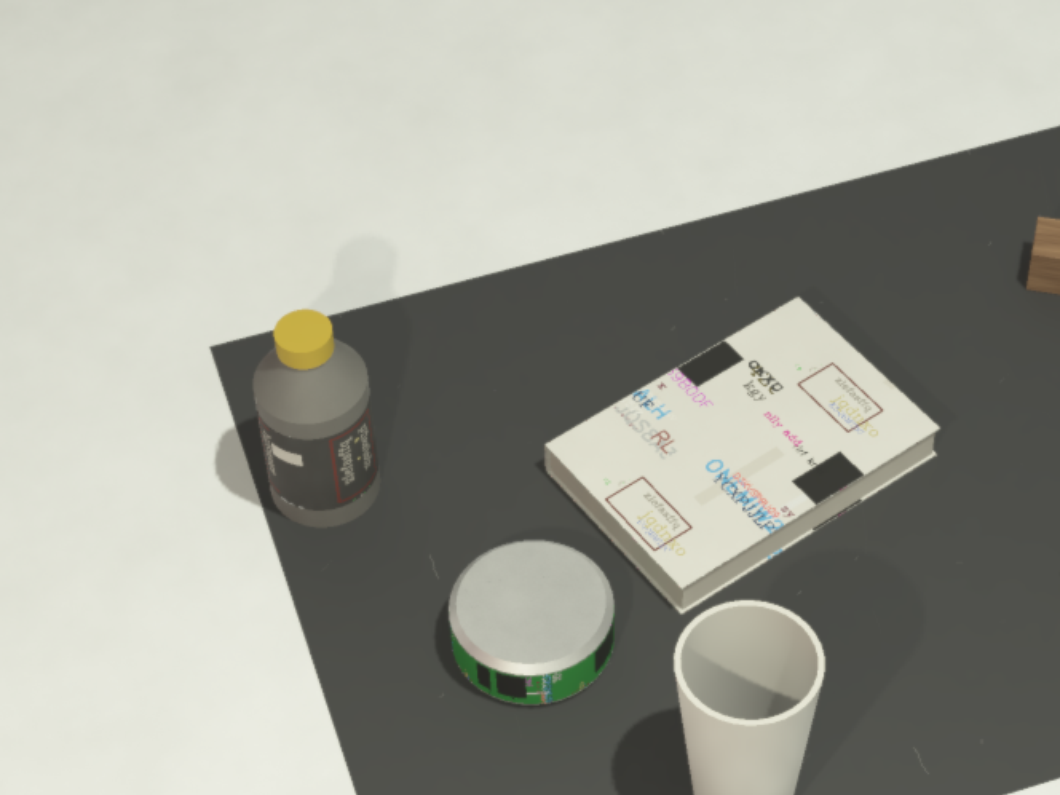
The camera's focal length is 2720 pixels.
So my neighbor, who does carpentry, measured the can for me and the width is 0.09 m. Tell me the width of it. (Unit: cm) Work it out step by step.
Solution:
Physical span ≈ 9.0 cm (from the question)
So the width is 9.0 cm.
